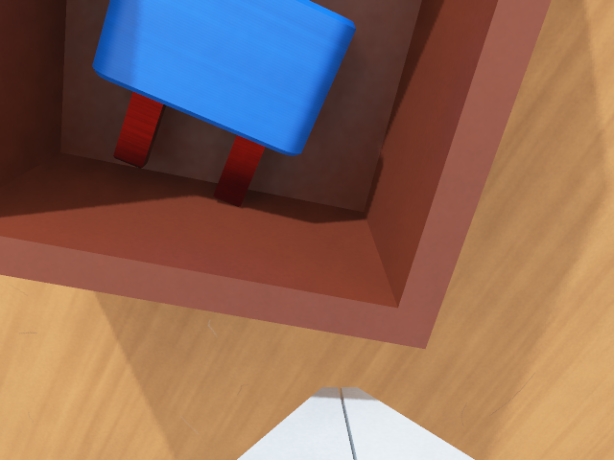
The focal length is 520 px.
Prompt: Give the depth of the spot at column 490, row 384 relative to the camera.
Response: 6.1 inches.

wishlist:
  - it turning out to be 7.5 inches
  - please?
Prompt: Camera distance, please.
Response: 6.1 inches.

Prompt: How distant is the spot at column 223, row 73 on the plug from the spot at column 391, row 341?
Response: 2.2 inches.

